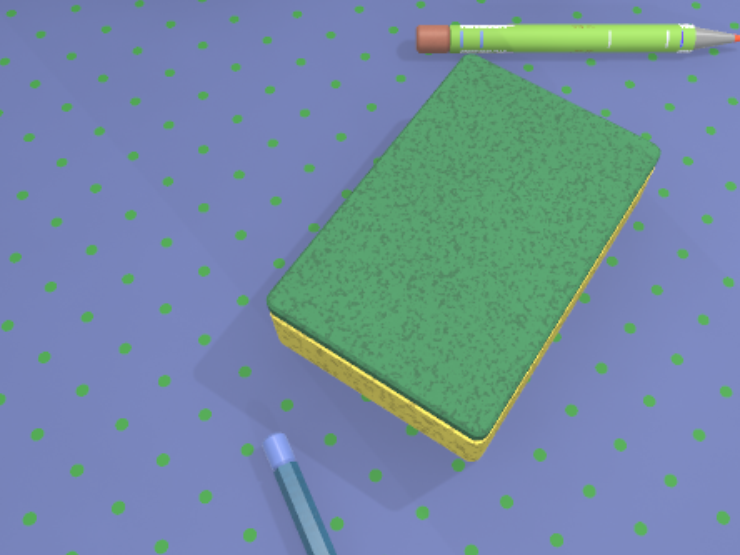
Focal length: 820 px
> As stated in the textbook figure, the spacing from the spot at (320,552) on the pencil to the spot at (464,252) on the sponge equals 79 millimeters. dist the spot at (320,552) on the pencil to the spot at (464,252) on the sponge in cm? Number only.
7.9
